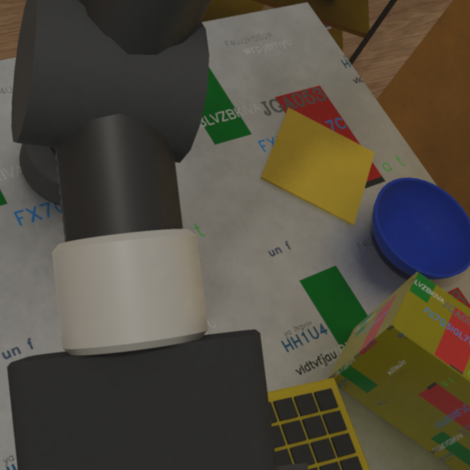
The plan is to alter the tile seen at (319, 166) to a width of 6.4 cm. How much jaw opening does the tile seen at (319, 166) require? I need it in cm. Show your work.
Distance from the camera ≈ 85.2 cm
Endpoints: (274, 142), (364, 188)
Span in the image = √((364 - 274)² + (188 - 142)²) = 101 px
Focal length ≈ 870 px
Real span = distance from the camera · span in the image / focal length = 85.2 · 101 / 870 = 9.9 cm
